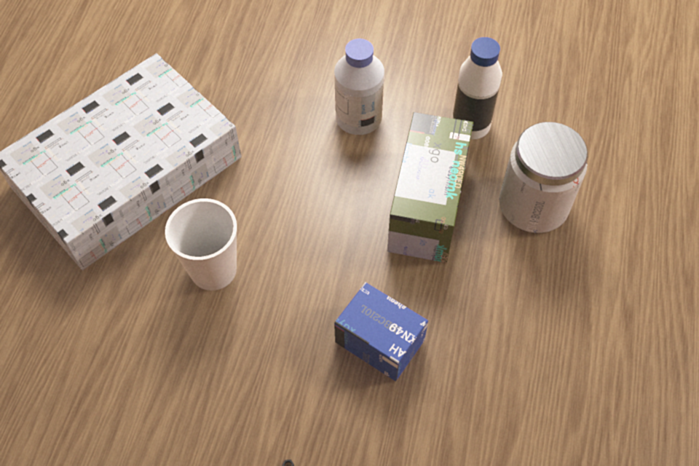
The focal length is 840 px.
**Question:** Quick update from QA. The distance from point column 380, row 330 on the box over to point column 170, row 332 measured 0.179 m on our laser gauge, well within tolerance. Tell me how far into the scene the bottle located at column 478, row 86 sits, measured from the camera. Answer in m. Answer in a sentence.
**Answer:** Relative to the camera, the bottle located at column 478, row 86 sits at a depth of 0.738 m.

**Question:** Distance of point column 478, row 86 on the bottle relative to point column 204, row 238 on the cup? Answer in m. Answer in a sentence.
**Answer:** In the real scene, point column 204, row 238 on the cup and point column 478, row 86 on the bottle are separated by 0.273 m, point to point.

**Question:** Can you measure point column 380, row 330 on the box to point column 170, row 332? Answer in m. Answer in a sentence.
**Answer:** From point column 380, row 330 on the box to point column 170, row 332 it is 0.179 m.

